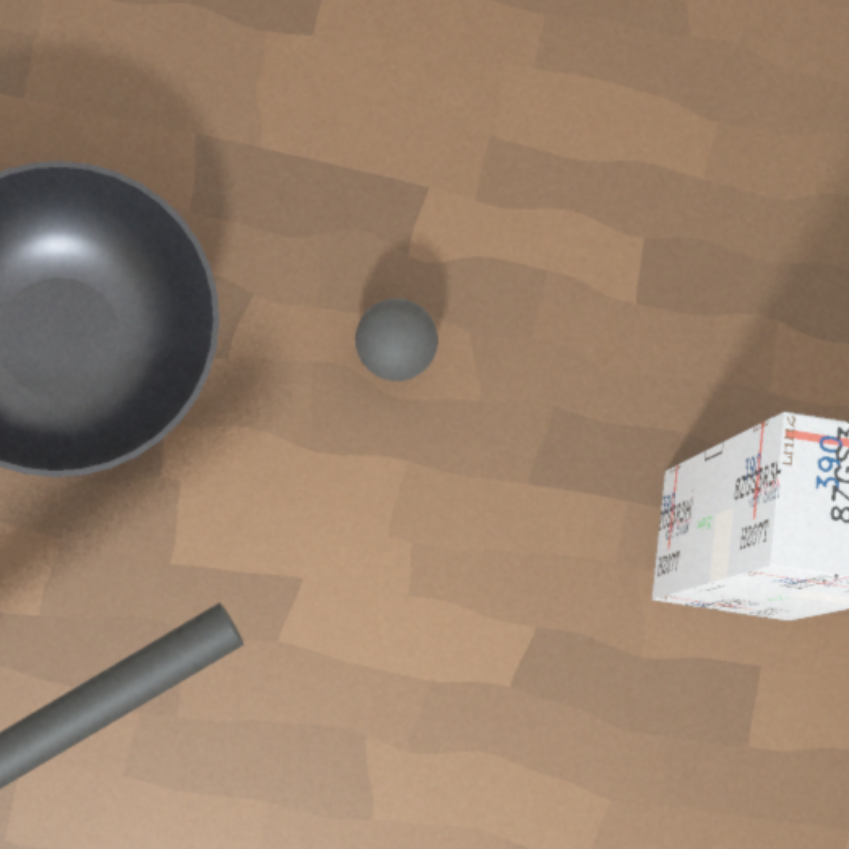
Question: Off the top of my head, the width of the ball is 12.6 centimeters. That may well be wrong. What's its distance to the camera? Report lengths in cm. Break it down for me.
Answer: True span ≈ 4.1 cm
Edges: (356, 340), (437, 340)
Span in the image = 437 - 356 = 81 px
Focal length ≈ 2220 px
Distance = focal length * true span / span in the image = 2220 * 4.1 / 81 = 112.4 cm
